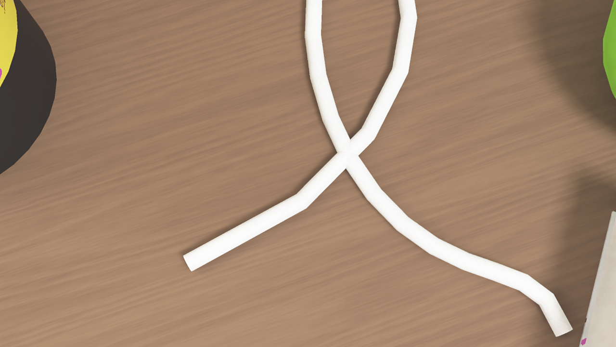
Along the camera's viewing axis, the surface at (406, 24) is 28.1 centimetres out.
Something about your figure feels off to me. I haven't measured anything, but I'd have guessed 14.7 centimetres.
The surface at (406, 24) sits 28.1 centimetres from the camera.
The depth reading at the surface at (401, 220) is 25.8 centimetres.
